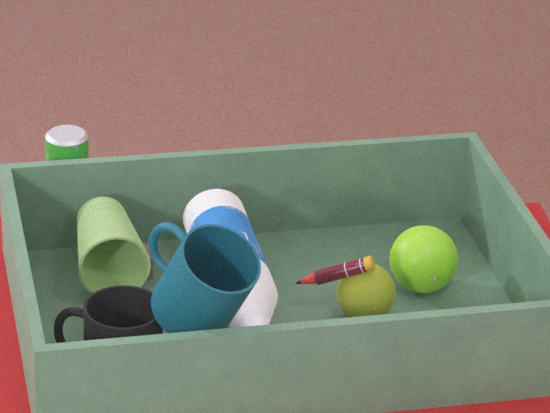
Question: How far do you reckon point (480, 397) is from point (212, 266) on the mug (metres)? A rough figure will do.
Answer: 0.3

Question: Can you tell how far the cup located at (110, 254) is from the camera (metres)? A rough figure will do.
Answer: 2.1

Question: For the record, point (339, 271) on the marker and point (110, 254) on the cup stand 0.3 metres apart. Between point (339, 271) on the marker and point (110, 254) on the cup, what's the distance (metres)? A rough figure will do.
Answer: 0.3

